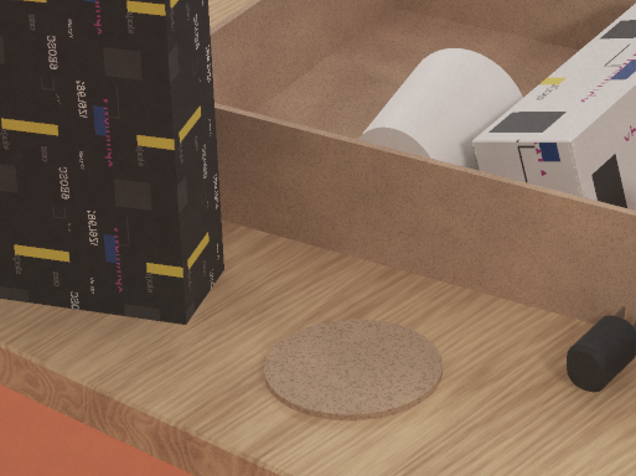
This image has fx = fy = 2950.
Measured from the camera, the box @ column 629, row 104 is 1.69 m away.
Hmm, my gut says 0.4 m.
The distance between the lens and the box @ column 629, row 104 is 1.69 m.
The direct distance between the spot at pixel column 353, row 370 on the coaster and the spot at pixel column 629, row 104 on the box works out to 0.24 m.
